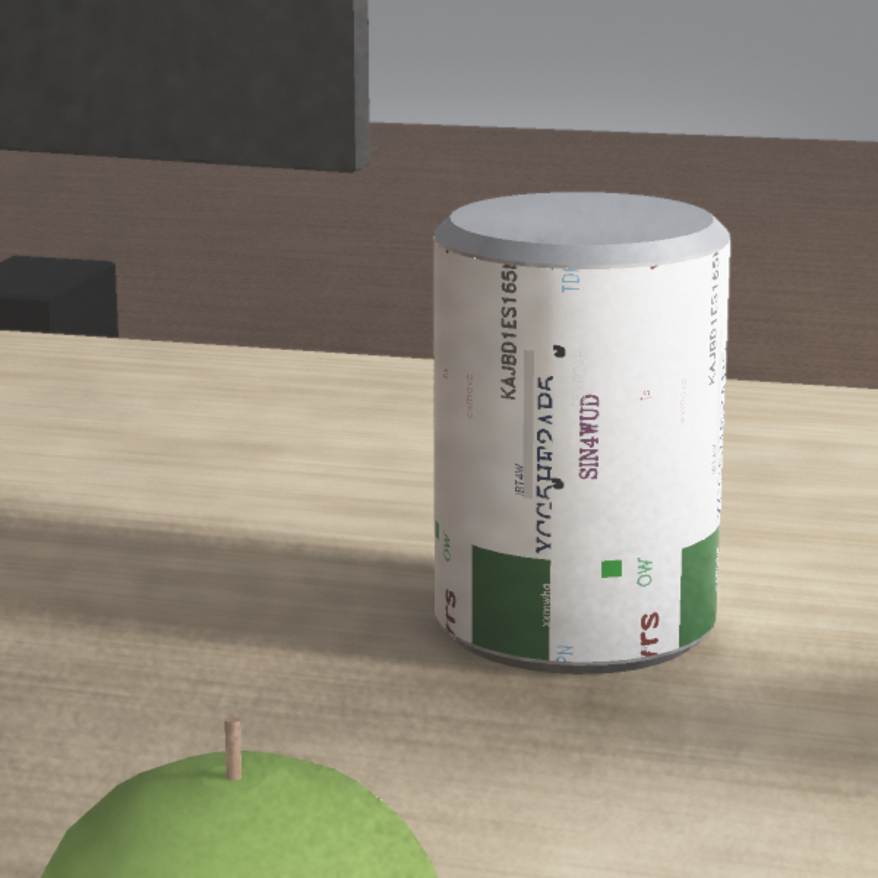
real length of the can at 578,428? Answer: around 12.5 cm
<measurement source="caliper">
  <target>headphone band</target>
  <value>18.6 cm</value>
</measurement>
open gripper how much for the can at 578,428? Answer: around 7.2 cm
